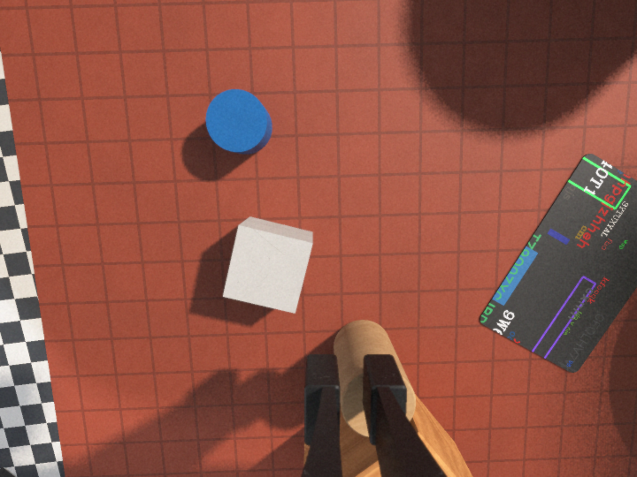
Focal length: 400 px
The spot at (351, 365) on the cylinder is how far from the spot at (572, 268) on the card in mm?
110
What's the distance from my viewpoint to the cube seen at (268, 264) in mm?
148
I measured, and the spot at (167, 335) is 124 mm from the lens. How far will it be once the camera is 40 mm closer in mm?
84
